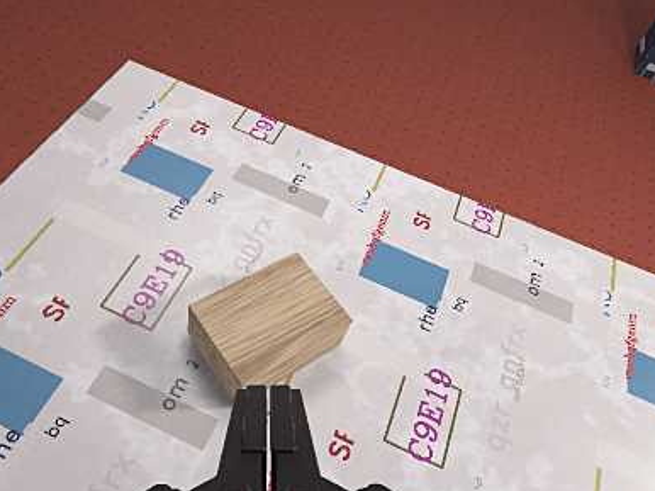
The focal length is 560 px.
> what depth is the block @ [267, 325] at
265 millimetres
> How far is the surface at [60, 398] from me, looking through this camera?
247 millimetres
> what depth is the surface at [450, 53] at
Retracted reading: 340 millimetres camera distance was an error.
1651 millimetres
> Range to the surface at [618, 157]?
1524 millimetres
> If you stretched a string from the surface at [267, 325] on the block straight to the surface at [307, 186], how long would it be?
124 millimetres
